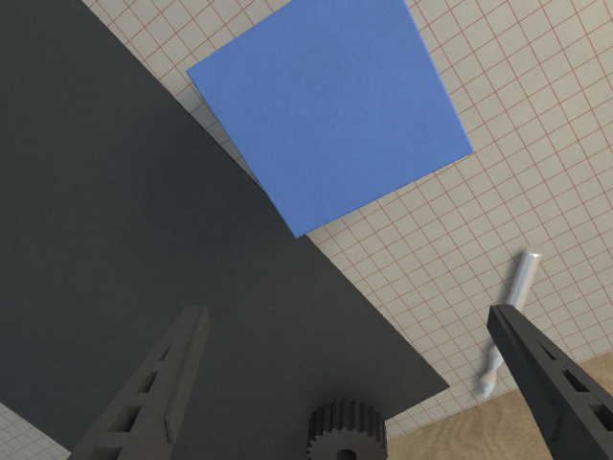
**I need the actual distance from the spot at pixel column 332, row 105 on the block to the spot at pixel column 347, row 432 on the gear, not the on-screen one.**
Somewhere around 17 centimeters.

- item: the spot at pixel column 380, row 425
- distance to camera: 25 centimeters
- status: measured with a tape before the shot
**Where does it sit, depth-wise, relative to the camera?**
From what you told me, 25 centimeters.

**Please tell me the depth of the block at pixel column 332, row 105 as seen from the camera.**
13.2 centimeters.

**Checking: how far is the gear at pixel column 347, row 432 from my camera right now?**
It's 24 centimeters away.

